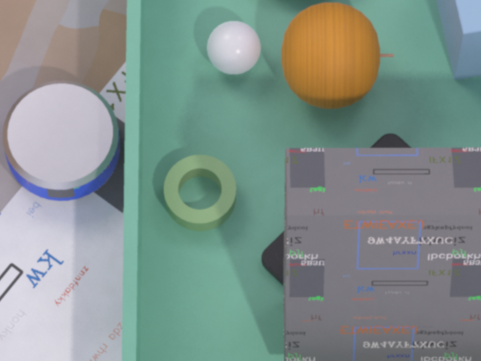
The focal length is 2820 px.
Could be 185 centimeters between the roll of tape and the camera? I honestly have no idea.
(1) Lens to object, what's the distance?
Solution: roughly 207 centimeters
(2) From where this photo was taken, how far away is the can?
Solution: roughly 206 centimeters
